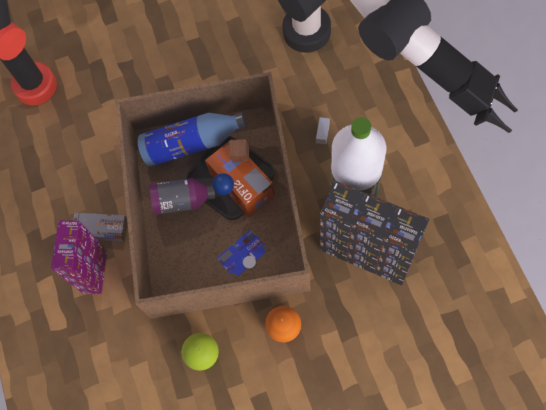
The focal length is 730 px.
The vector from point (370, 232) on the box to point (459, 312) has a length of 11 inches.
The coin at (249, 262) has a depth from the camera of 53.7 inches.
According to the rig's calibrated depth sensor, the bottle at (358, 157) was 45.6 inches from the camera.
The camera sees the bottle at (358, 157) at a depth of 45.6 inches.
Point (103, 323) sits 53.4 inches from the camera.
